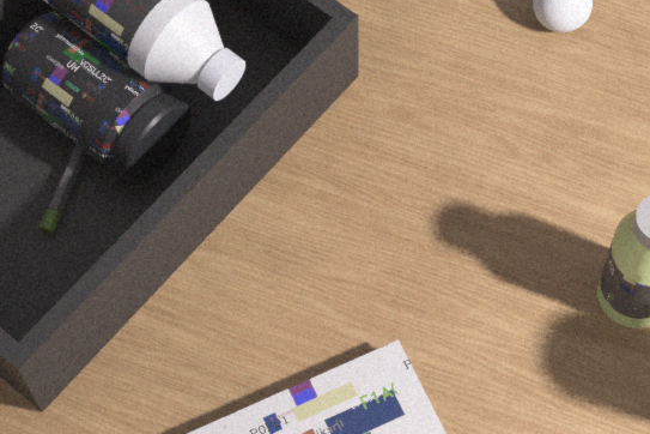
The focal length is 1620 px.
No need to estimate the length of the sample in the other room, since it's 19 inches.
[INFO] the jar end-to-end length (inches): 5
